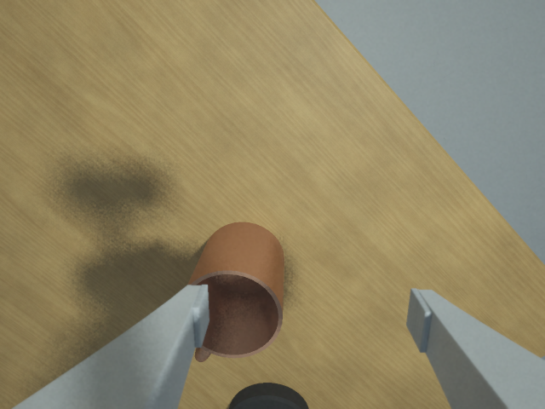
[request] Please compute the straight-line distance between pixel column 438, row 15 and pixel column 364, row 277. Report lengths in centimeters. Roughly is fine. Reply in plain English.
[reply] About 81 centimetres, straight-line.
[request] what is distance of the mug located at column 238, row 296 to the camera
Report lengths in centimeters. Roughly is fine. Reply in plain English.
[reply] Looks like 37 centimetres.
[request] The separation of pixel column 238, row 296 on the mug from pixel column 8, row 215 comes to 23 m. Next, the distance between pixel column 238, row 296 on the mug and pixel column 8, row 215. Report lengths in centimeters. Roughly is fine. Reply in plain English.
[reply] Roughly 23 centimetres. The 23 m figure must have the wrong number or unit.
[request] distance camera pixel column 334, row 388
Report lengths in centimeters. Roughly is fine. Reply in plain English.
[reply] Roughly 42 centimetres from the viewpoint.
